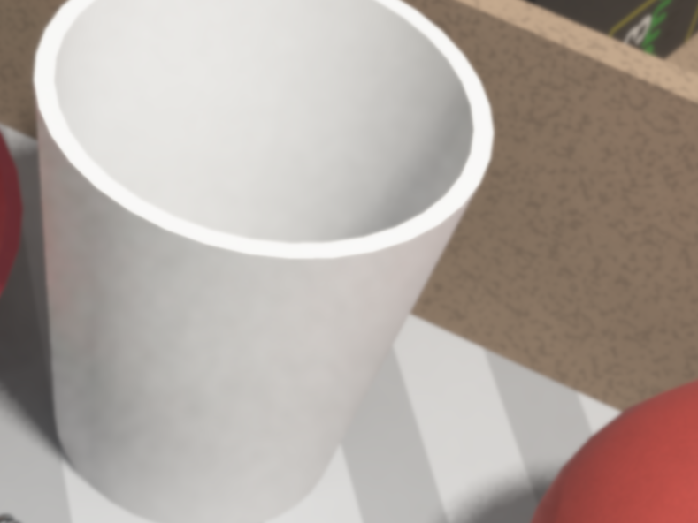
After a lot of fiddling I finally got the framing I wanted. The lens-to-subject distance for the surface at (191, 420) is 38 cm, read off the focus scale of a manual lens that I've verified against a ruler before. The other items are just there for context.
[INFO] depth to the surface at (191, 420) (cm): 38
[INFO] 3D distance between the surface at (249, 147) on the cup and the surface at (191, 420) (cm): 6
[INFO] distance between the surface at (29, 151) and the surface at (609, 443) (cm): 17
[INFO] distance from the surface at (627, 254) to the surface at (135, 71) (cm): 10
